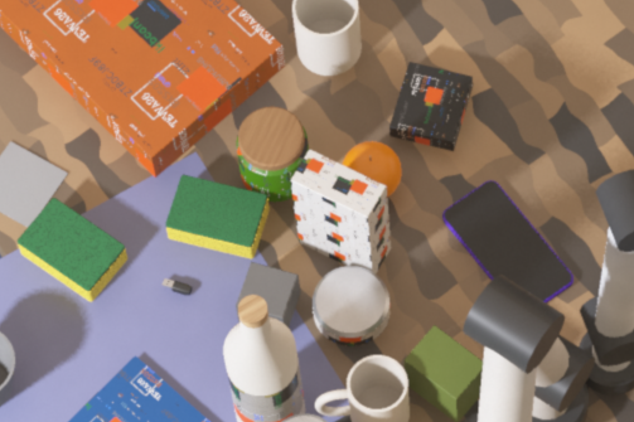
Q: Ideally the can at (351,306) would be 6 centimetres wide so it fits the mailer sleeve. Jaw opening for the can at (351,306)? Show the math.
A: Distance ≈ 382.2 cm
Opposite edges: (313, 306), (388, 306)
Size in pixels = 388 - 313 = 75 px
Focal length ≈ 3480 px
Actual size = distance * size in pixels / focal length = 382.2 * 75 / 3480 = 8.2 cm
